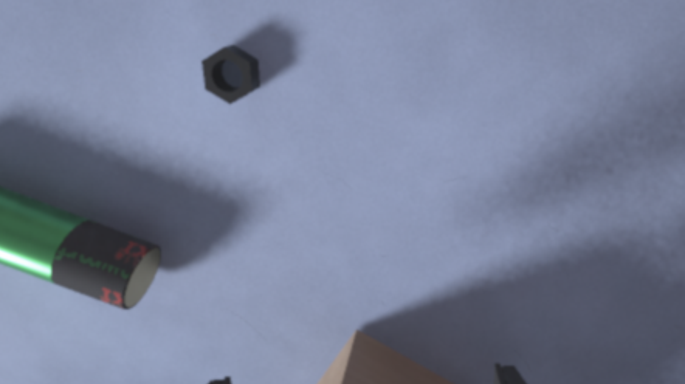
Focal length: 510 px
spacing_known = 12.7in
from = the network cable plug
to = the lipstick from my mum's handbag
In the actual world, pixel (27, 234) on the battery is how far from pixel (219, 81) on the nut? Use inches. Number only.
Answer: 2.8
